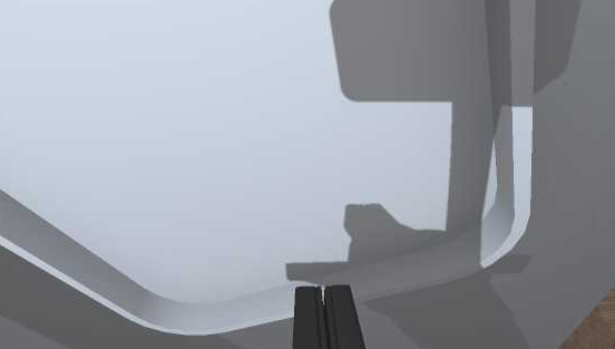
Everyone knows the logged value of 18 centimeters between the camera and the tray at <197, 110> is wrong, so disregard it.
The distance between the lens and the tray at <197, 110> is 17 centimeters.
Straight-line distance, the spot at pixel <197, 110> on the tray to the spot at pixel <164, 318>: 18 centimeters.
